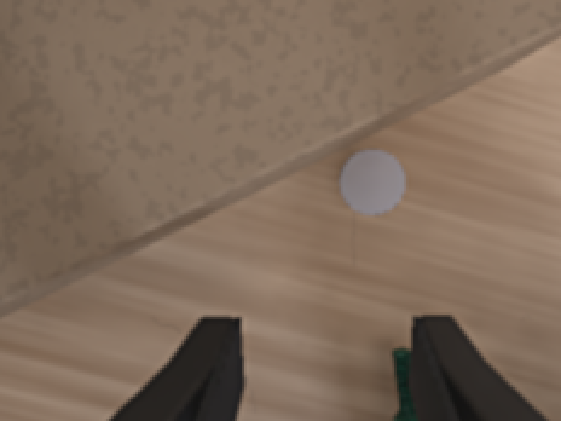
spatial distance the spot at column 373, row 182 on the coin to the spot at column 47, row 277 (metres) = 0.09
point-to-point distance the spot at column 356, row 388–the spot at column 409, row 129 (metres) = 0.09
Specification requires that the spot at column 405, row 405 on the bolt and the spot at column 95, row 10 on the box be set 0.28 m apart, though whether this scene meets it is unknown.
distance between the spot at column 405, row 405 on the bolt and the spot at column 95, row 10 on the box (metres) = 0.13
